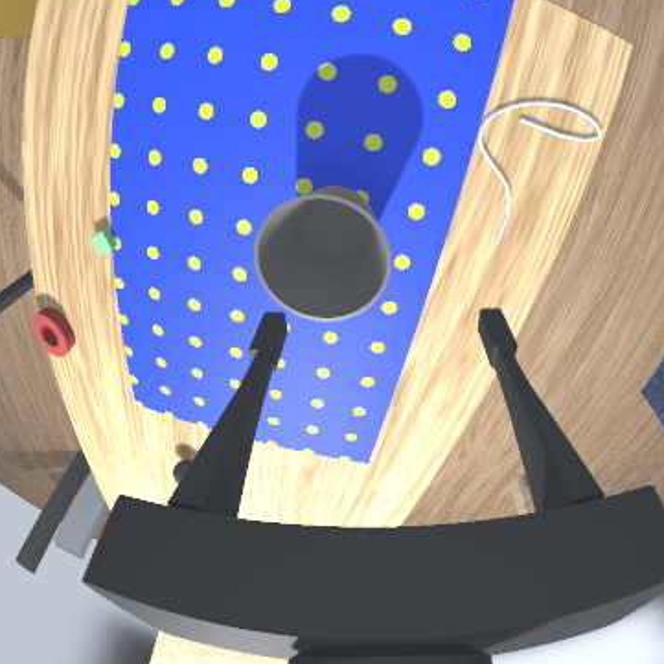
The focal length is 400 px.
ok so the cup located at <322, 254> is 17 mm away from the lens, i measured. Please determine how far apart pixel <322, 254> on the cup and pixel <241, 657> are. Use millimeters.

Roughly 1640 mm.

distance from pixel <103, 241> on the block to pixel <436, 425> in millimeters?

Roughly 404 mm.

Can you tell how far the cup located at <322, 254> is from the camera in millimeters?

About 328 mm, going by the photo. Is 17 mm a typo?

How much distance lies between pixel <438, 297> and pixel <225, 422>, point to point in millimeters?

Roughly 261 mm.

